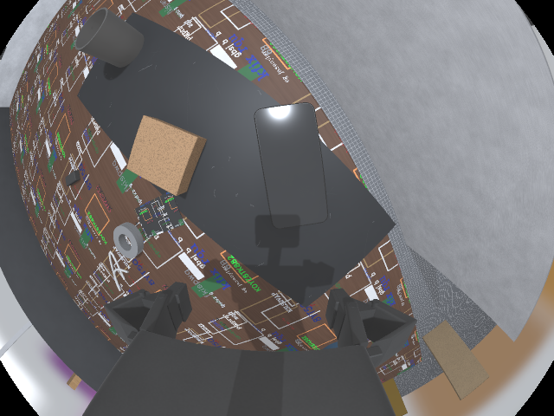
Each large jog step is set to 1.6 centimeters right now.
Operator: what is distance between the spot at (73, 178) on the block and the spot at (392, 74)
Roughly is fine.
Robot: 78 centimeters.
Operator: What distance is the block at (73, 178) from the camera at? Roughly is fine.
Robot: 24 centimeters.
